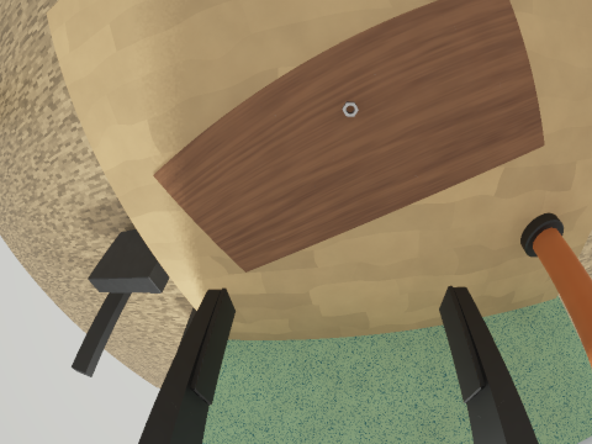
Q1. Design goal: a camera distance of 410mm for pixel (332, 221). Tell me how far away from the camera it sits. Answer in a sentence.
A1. Pixel (332, 221) has a depth from the camera of 409mm.

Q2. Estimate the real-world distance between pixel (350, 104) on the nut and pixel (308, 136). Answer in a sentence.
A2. As the crow flies, pixel (350, 104) on the nut to pixel (308, 136) is 66mm.

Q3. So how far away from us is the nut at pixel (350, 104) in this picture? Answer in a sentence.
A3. Relative to the camera, the nut at pixel (350, 104) sits at a depth of 293mm.

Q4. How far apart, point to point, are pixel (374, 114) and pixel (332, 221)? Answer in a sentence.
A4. Pixel (374, 114) and pixel (332, 221) are 168mm apart.

